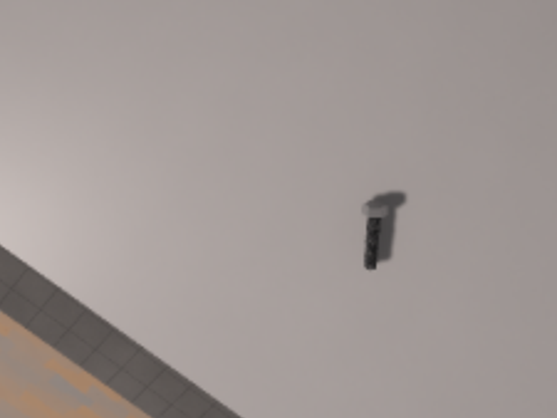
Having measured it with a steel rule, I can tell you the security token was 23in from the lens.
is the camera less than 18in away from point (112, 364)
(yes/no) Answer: Yes.
